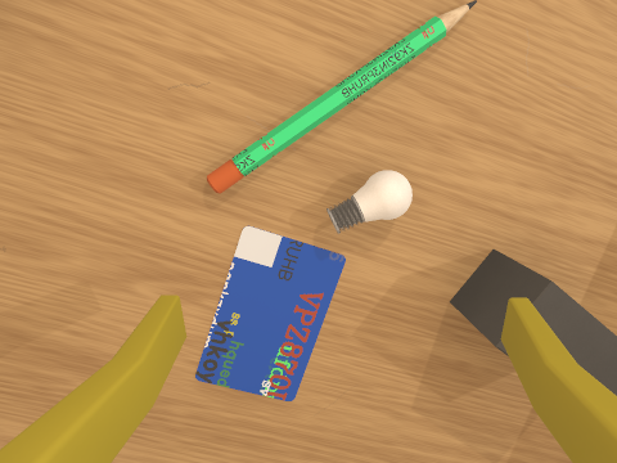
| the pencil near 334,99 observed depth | 8 inches. |
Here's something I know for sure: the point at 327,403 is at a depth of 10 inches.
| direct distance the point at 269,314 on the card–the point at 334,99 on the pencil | 4 inches. |
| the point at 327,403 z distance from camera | 10 inches. |
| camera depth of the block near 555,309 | 8 inches. |
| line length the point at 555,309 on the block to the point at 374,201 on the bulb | 4 inches. |
